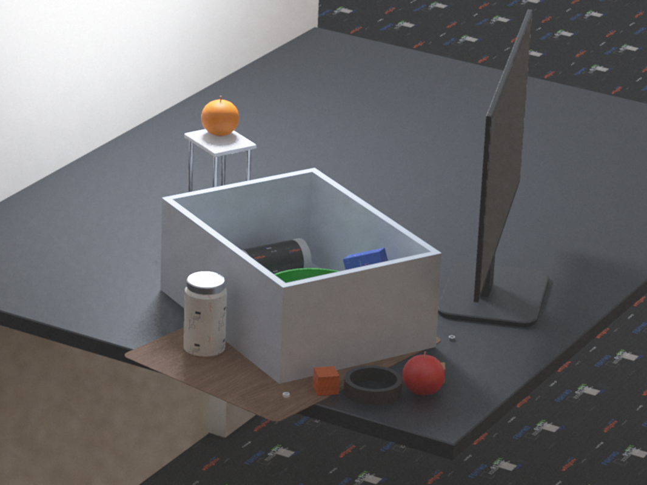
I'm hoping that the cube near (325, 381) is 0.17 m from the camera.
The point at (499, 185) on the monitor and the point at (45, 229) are 0.86 m apart.
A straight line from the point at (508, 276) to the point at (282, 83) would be 1.01 m long.
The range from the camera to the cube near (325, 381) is 4.66 m.
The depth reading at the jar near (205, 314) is 4.74 m.
